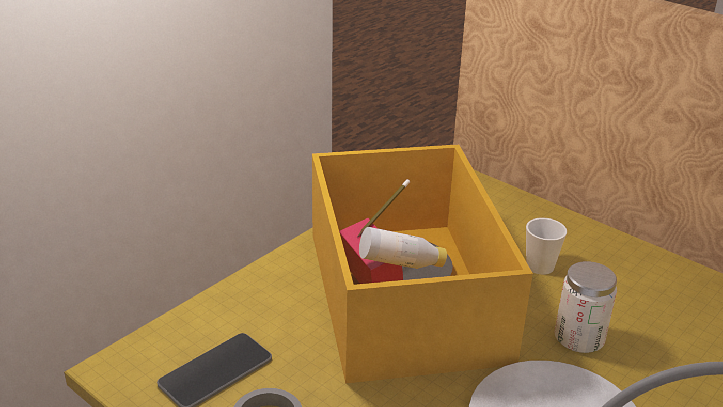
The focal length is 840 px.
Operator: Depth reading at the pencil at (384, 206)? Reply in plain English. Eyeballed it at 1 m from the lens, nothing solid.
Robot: The range from the camera to the pencil at (384, 206) is 1.38 m.
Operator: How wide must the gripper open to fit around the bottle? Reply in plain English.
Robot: For the bottle, the width is 0.05 m.
